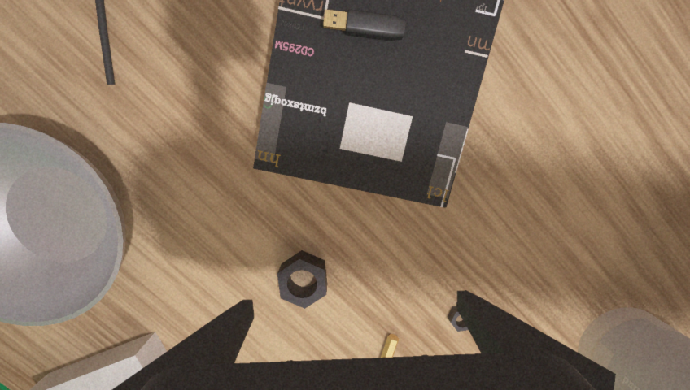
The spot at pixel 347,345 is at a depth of 27.2 centimeters.
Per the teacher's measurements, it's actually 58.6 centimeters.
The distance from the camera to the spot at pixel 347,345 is 58.6 centimeters.
